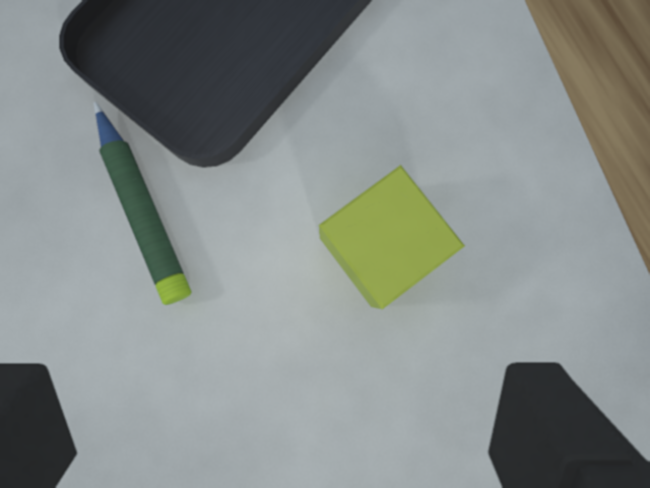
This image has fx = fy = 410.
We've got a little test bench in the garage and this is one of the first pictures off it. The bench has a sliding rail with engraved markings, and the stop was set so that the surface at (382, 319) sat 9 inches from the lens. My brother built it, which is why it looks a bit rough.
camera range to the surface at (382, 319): 9 inches.
